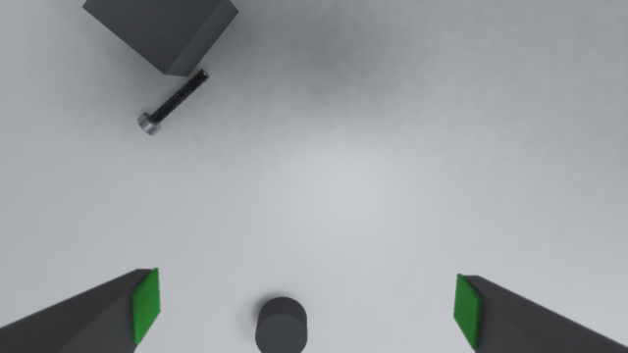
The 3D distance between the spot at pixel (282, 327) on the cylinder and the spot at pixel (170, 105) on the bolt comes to 6.6 in.
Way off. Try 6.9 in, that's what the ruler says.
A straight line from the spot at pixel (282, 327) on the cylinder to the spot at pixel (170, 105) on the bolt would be 6.9 in long.
